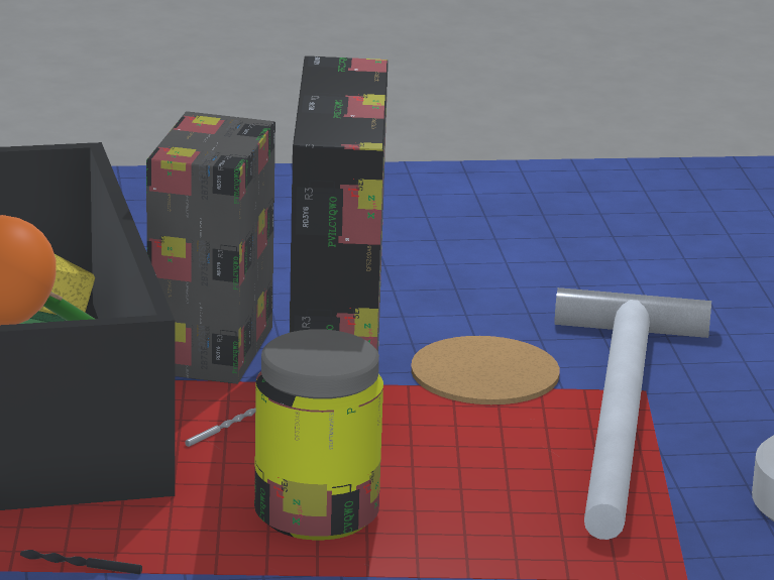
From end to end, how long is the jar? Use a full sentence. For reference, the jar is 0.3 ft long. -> The span of the jar along its longest direction is 0.3 ft.
